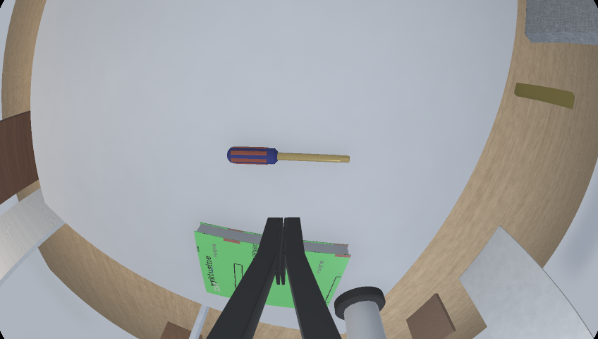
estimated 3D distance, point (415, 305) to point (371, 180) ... 1.85 m
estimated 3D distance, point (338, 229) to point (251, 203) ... 0.11 m
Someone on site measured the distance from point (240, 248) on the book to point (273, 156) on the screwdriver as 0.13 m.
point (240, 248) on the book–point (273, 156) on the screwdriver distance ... 0.13 m
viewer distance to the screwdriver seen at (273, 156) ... 0.21 m
